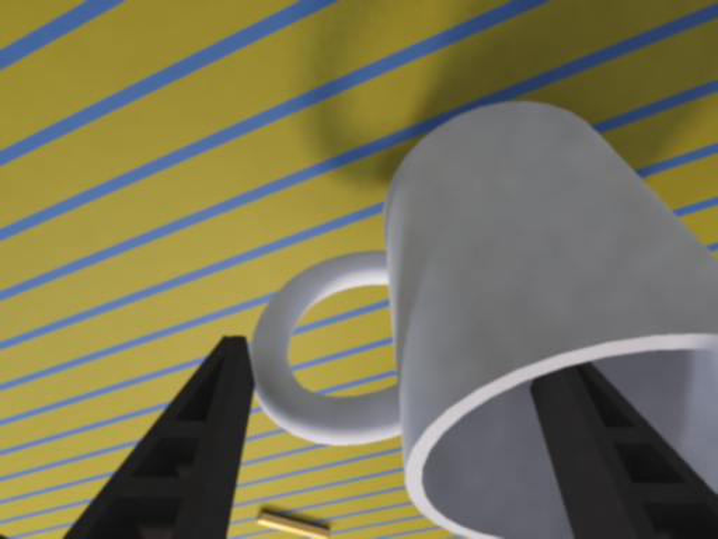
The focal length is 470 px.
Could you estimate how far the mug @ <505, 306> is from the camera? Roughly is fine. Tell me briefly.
About 8 centimeters.

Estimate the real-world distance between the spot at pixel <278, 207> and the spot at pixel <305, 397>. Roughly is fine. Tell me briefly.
My estimate is 7 centimeters.

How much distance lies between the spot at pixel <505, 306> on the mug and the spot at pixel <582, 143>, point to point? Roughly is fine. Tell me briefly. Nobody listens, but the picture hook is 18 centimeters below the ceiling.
It's about 6 centimeters.

